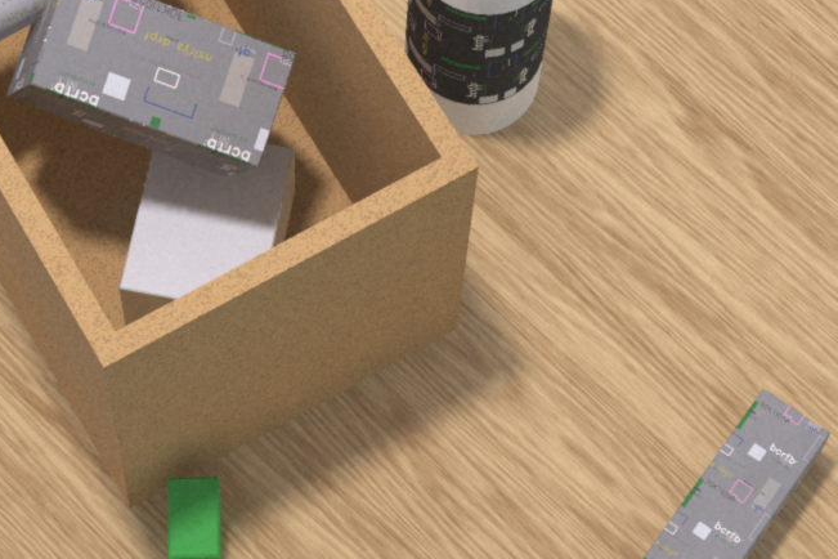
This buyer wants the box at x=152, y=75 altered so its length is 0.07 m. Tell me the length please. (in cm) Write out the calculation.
Depth: about 150.2 cm
Opposite edges: (30, 30), (273, 118)
Apparent span = sqrt((273 - 30)^2 + (118 - 30)^2) = 258 px
Focal length: about 2980 px
Real span = depth * apparent span / focal length = 150.2 * 258 / 2980 = 13.0 cm
